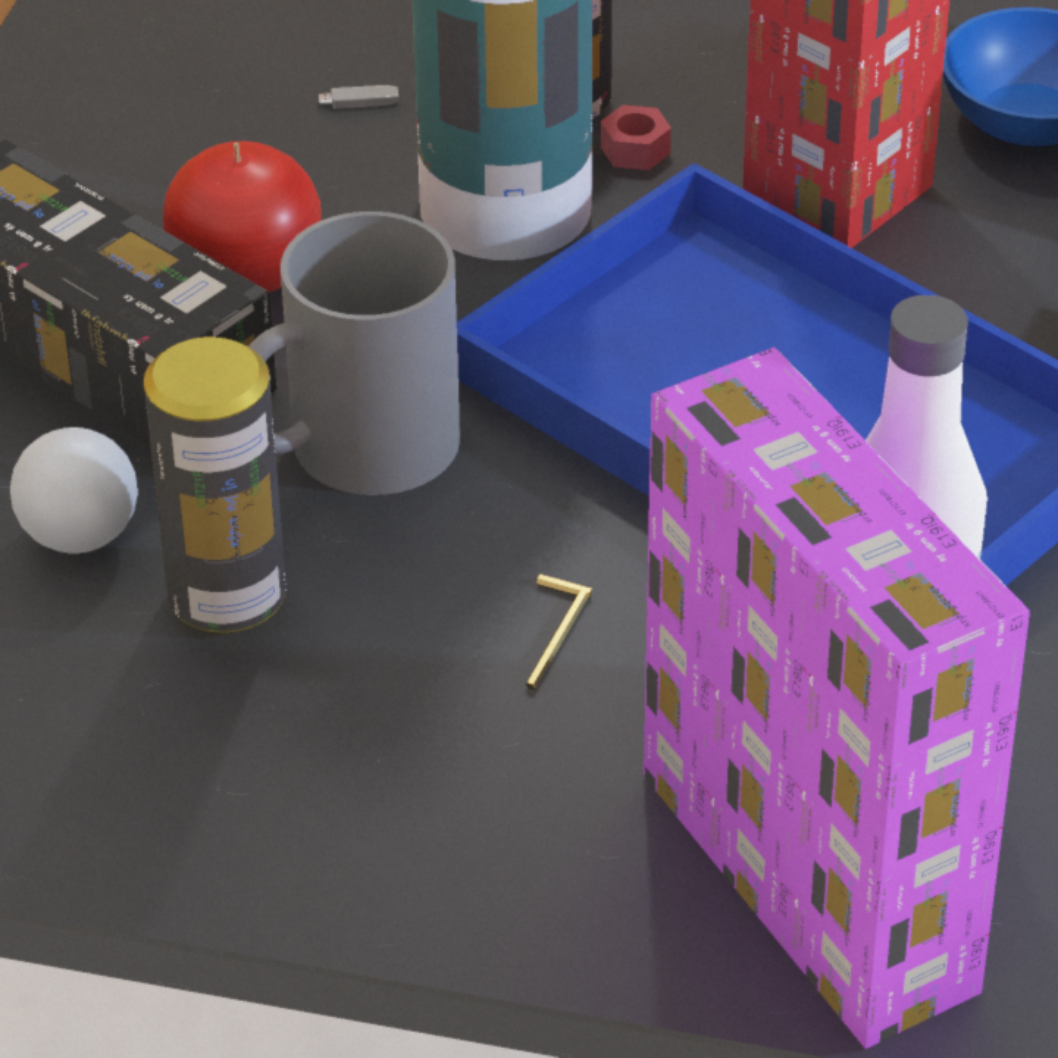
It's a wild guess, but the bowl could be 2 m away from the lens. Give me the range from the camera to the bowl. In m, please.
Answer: Depth: 1.86 m.
